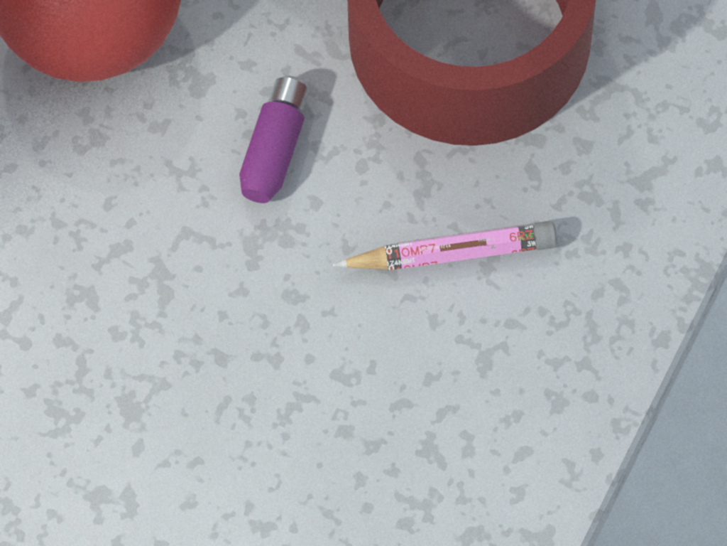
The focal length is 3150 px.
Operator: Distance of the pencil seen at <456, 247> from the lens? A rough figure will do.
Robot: Around 47 inches.
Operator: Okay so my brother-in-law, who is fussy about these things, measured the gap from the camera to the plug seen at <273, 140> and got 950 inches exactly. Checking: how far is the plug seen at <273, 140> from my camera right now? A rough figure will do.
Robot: 950 inches can't be right. It looks like about 48 inches.
